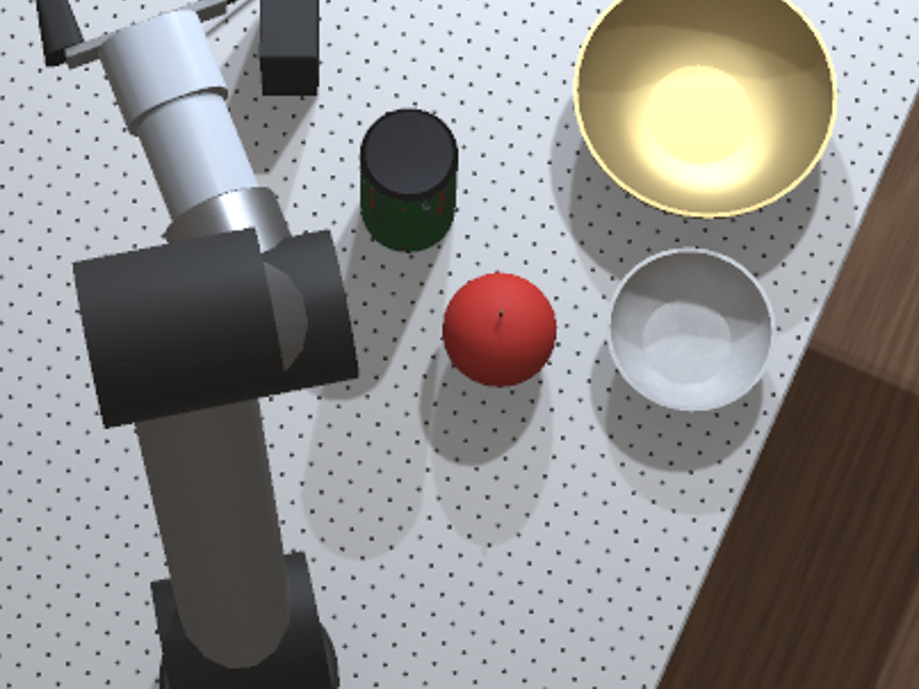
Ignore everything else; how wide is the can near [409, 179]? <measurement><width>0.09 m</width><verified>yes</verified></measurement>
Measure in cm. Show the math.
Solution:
Physical size ≈ 9.0 cm (as stated)
Answer: 9.0 cm
